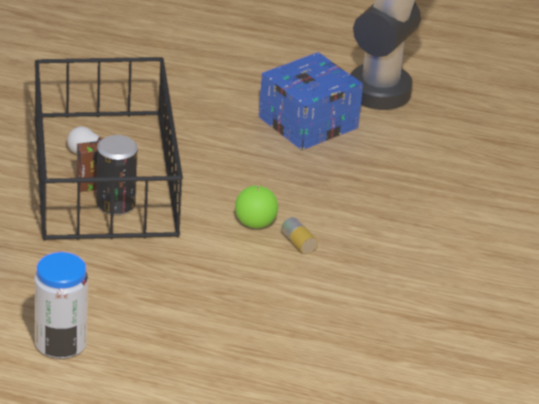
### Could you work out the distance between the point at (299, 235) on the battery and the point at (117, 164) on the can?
About 1 ft.

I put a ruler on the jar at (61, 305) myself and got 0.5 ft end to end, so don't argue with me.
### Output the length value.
0.5 ft.

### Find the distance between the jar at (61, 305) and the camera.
About 9.8 ft.

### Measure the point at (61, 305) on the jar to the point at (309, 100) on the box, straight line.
About 2.2 ft.

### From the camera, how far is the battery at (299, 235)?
About 10.6 ft.

